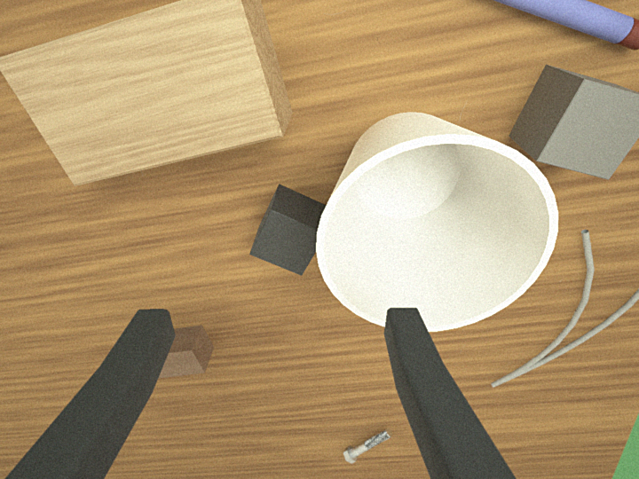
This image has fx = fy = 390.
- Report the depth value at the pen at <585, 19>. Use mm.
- 167 mm
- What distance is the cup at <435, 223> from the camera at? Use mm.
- 220 mm
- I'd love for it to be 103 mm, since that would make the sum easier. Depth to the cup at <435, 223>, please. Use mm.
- 220 mm
